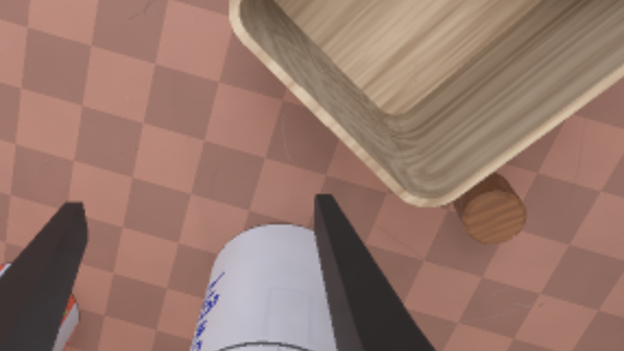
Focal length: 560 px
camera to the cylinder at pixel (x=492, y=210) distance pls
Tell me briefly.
I'd estimate 225 mm.

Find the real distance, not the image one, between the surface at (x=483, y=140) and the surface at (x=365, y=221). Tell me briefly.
They're about 92 mm apart.

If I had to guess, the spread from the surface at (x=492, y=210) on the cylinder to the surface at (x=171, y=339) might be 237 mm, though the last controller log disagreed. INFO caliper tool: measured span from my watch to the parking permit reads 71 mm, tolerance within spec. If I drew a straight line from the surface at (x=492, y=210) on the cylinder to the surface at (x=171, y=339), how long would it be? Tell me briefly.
166 mm

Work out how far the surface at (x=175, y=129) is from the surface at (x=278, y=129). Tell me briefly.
It's about 44 mm.

